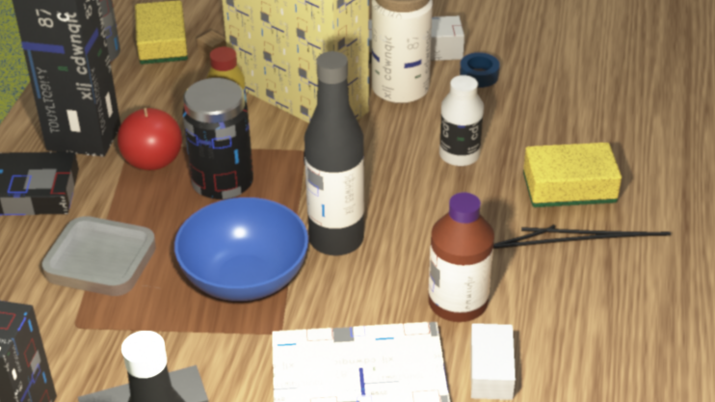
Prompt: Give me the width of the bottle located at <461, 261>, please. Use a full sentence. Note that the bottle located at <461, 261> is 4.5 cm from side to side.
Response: In reality, the bottle located at <461, 261> is 4.5 cm wide.

